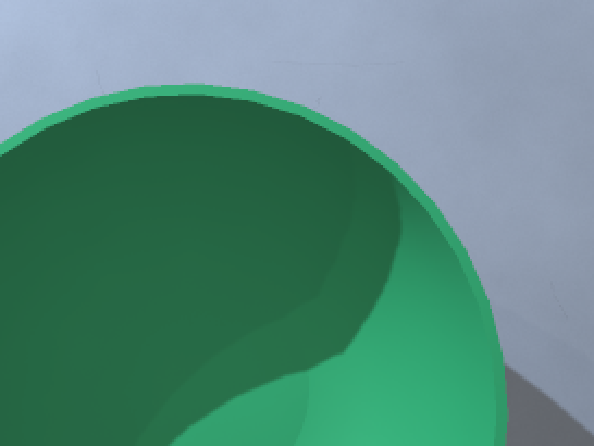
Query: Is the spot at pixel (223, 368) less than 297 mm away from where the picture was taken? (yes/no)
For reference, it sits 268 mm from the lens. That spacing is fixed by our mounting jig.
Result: Yes
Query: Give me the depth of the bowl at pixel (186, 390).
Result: 267 mm
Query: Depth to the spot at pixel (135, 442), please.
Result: 266 mm
